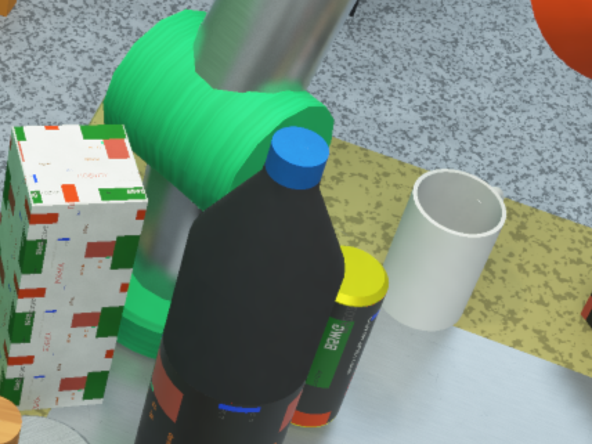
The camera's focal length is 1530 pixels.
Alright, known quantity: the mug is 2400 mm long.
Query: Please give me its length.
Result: That 2400 mm doesn't fit this picture. I'd estimate 120 mm.
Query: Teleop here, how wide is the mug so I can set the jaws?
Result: Probably around 69 mm.
